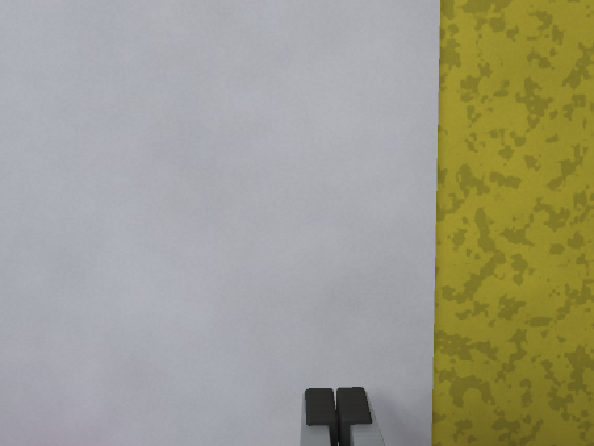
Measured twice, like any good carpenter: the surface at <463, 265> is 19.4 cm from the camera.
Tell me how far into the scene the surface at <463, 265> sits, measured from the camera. 19.4 cm
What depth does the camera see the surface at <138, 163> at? approximately 18.3 cm
